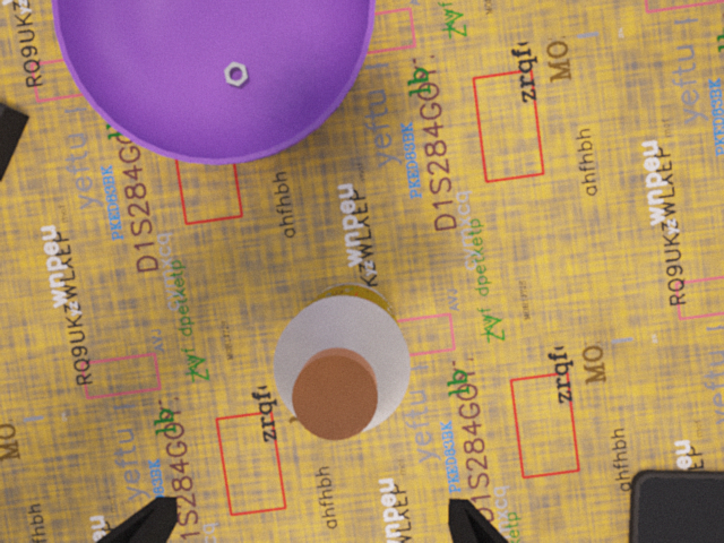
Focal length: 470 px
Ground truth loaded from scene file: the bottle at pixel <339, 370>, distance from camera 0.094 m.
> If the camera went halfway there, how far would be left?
0.047 m
